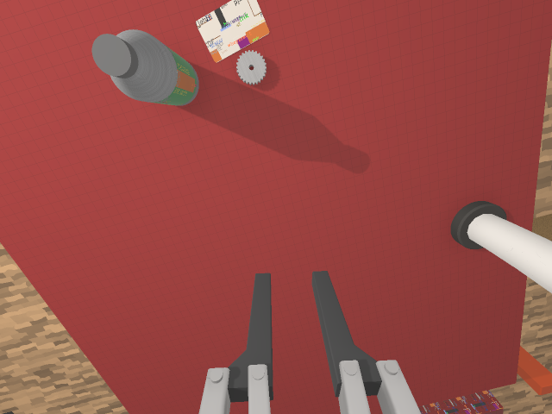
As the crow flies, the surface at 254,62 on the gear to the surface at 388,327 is 570 mm.
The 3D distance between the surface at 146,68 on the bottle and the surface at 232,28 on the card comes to 171 mm.
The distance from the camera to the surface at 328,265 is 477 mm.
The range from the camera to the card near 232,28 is 338 mm.
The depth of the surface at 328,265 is 477 mm.
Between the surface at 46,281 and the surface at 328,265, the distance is 520 mm.
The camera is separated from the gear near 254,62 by 342 mm.
